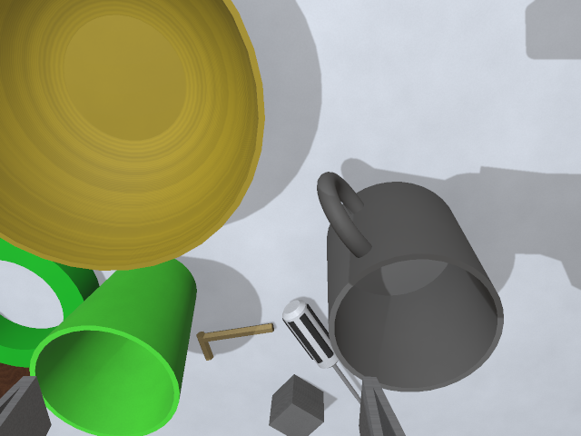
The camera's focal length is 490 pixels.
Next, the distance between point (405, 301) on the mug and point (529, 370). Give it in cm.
around 12.3 centimetres
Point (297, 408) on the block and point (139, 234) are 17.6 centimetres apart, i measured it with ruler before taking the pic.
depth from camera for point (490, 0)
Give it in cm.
around 25.9 centimetres
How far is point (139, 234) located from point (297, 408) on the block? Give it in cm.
17.6 centimetres
